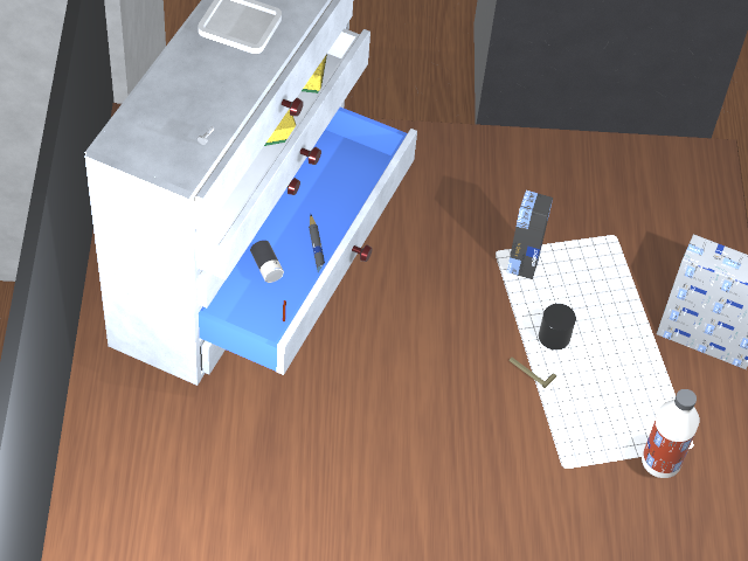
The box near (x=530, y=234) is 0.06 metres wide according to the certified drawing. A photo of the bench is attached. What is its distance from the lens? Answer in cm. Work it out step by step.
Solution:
Physical span = 6.0 cm (from the question)
Opposite edges: (515, 231), (543, 238)
Apparent span = sqrt((543 - 515)^2 + (238 - 231)^2) = 29 px
Focal length ≈ 1690 px
Distance from the camera = focal length * physical span / apparent span = 1690 * 6.0 / 29 = 349.7 cm
